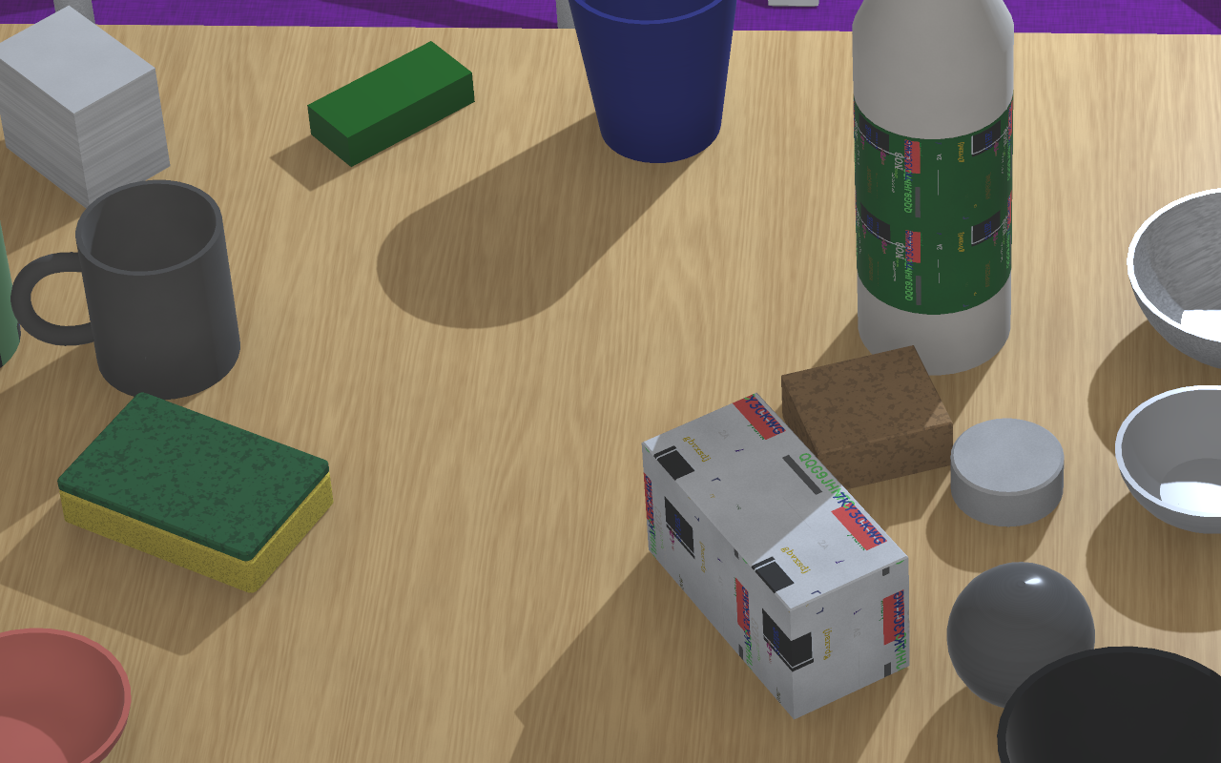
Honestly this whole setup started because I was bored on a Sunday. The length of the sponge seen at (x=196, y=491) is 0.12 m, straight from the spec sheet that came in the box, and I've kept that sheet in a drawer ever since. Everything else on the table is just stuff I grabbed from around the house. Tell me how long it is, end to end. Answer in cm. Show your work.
Actual size ≈ 12.0 cm (as stated)
There's nothing to calculate: the length is 12.0 cm.
